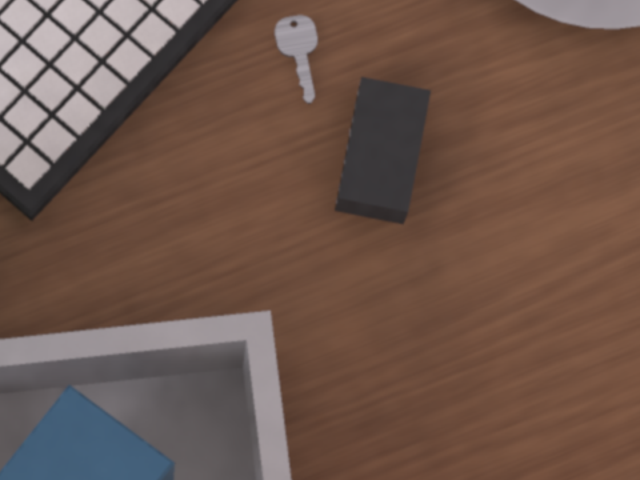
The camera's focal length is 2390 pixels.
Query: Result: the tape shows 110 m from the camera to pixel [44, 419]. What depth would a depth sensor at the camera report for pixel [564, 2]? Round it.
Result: 124cm
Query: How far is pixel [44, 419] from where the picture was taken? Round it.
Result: That 110 m doesn't fit this picture. I'd estimate 108cm.
